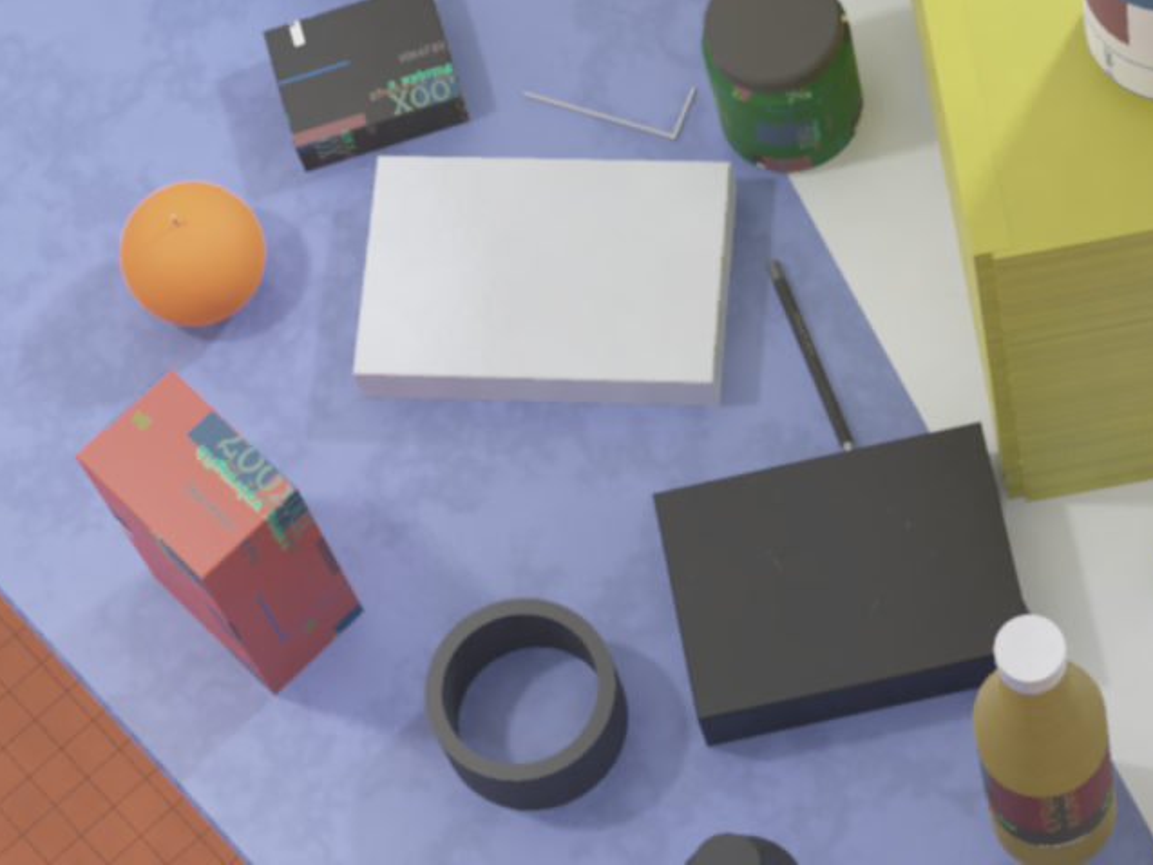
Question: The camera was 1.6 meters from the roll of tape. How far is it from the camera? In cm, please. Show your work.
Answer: Depth ≈ 160.0 cm (your figure)
No estimate is needed, so the answer is 160.0 cm.
